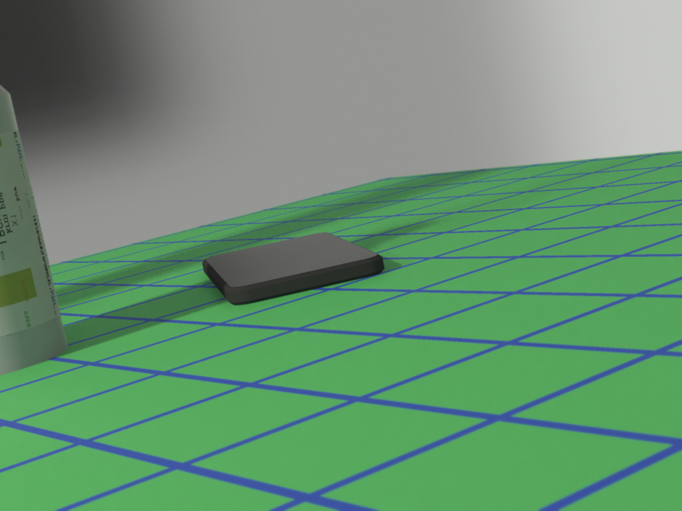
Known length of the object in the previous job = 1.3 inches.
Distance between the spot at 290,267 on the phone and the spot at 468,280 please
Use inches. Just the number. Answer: 4.4
